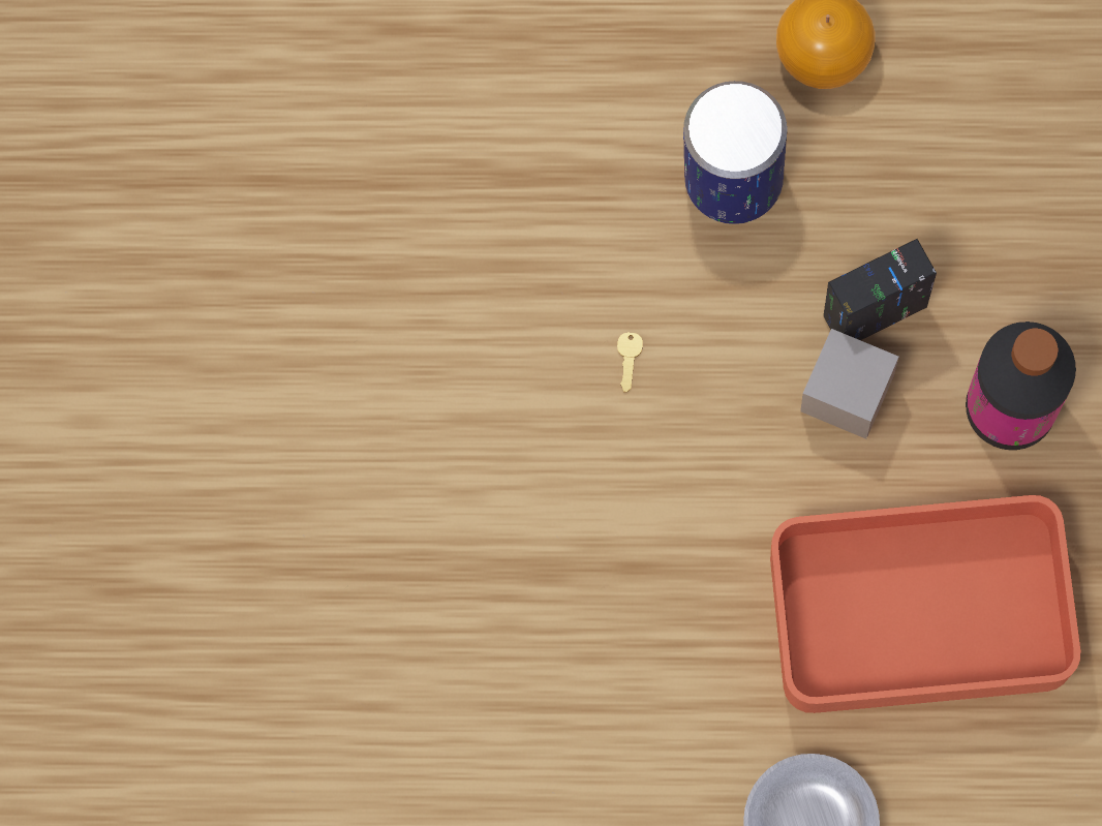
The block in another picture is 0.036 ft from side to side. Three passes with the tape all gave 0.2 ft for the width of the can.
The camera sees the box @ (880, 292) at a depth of 5.3 ft.
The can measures 0.2 ft across.
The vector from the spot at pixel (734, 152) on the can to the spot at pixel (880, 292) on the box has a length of 0.4 ft.
